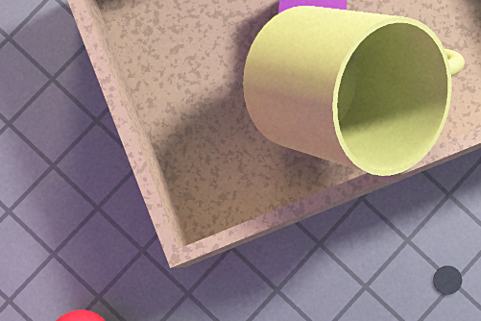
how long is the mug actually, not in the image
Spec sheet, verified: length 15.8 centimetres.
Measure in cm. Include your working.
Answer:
True size ≈ 15.8 cm (from the question)
No estimate is needed, so the answer is 15.8 cm.
